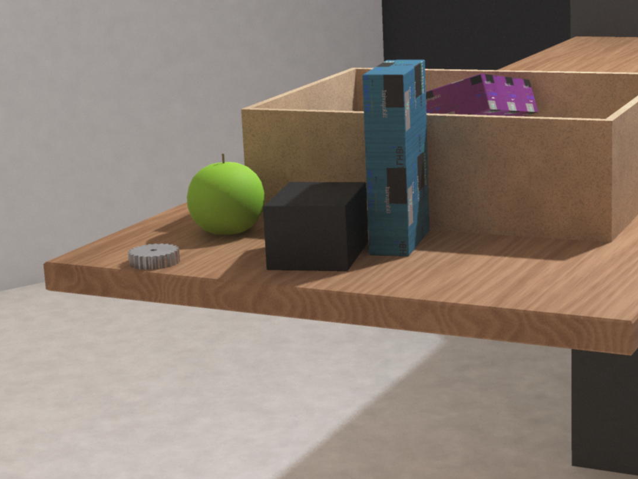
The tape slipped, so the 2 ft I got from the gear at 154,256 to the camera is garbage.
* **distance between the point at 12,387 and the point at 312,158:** 8 ft
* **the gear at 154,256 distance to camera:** 5 ft
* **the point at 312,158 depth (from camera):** 5 ft
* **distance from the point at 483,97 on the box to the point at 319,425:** 7 ft
